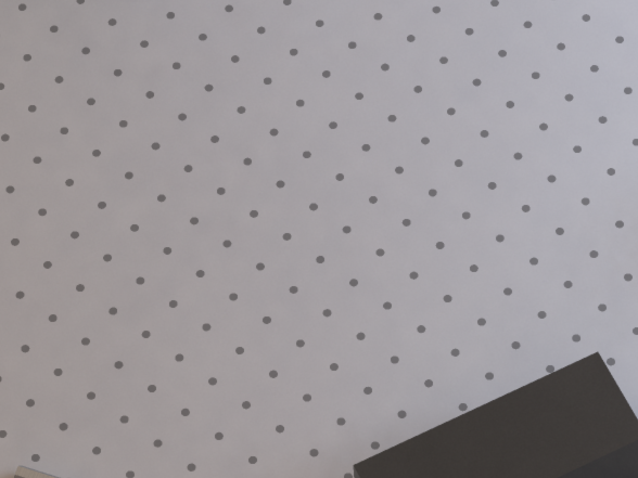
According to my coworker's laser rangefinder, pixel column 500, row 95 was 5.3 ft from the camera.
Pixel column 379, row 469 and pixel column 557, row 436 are 0.2 ft apart.
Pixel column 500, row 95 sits 5.3 ft from the camera.
